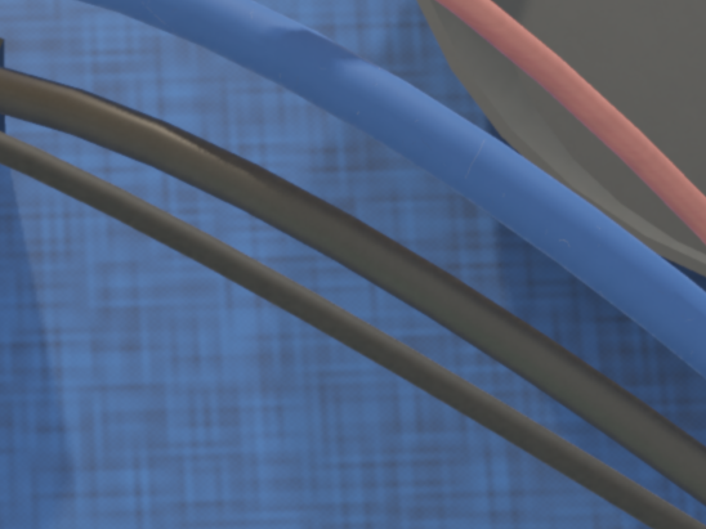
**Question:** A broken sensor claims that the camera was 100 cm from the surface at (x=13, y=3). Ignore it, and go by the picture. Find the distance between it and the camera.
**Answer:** 120.4 cm

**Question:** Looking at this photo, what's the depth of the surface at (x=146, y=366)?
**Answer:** 116.1 cm

